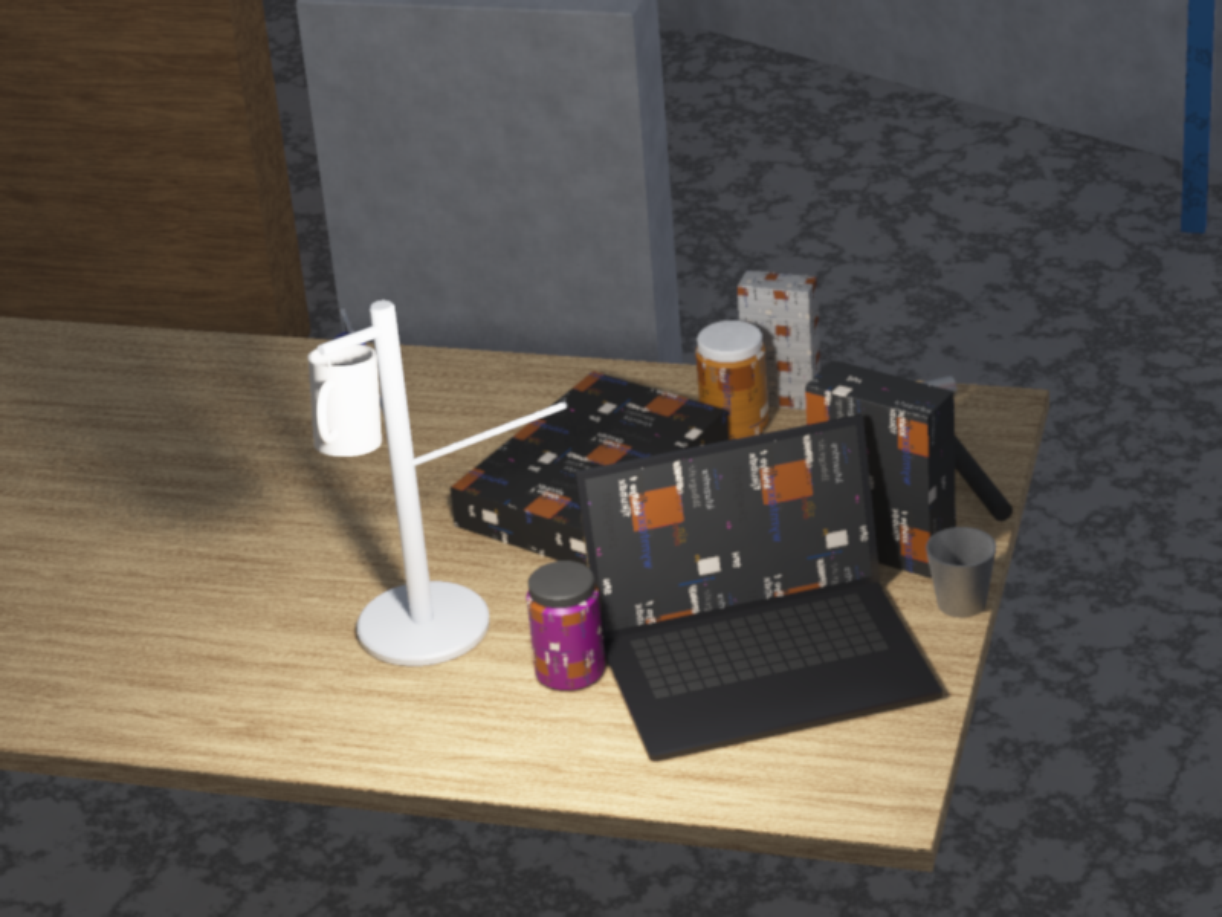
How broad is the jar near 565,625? ~7 centimeters
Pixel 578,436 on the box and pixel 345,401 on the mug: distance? ~52 centimeters
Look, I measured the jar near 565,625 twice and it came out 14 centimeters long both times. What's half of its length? 7 centimeters
